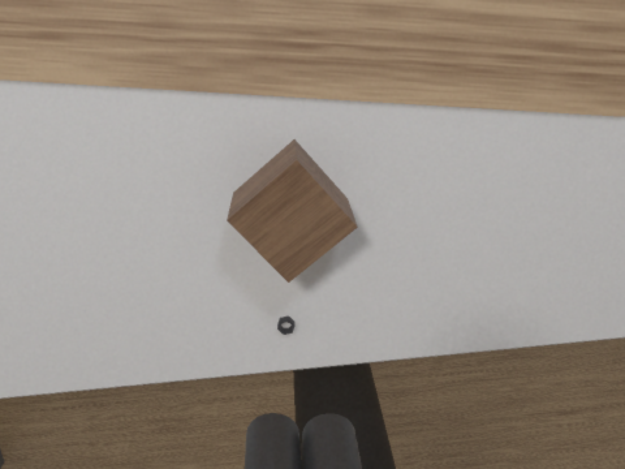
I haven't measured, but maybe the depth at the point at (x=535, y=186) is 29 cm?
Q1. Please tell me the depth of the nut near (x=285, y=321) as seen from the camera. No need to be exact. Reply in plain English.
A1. Depth: 36 cm.

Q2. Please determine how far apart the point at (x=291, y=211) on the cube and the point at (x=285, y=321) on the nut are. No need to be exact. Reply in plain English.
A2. That's roughly 9 cm.

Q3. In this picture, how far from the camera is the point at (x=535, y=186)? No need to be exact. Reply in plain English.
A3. 34 cm, roughly.

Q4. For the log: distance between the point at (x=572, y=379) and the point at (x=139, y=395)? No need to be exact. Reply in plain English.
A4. About 105 cm apart.

